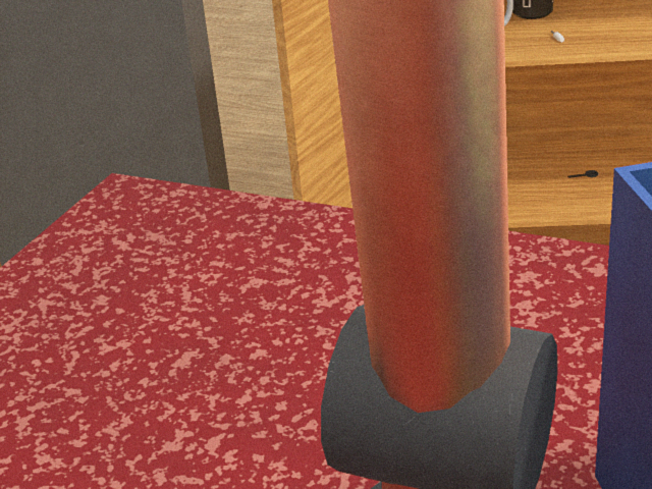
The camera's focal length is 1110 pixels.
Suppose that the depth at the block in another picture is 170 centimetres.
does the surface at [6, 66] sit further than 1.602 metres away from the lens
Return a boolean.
True
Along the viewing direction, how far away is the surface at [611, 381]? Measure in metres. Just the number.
0.643
